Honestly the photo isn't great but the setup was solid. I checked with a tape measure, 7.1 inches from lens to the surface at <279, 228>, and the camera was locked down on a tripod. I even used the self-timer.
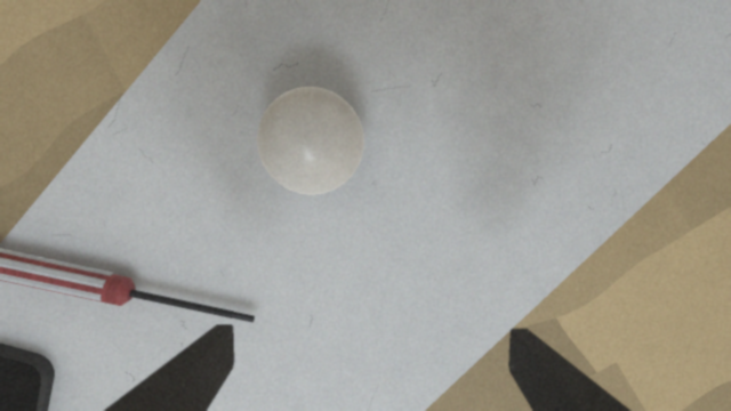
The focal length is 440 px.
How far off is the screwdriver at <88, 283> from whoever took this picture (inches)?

6.8

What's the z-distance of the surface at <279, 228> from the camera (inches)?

7.1

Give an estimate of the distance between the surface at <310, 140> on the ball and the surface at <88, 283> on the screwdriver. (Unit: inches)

4.4

